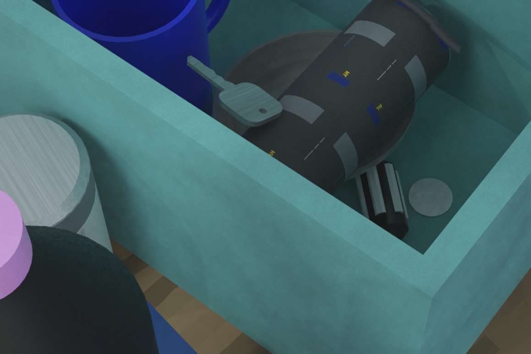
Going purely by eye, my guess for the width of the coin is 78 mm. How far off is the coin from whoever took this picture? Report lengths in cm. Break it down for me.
True span ≈ 2.4 cm
Edges: (408, 198), (453, 198)
Apparent span = 453 - 408 = 45 px
Focal length ≈ 1290 px
Depth = focal length * true span / apparent span = 1290 * 2.4 / 45 = 68.8 cm
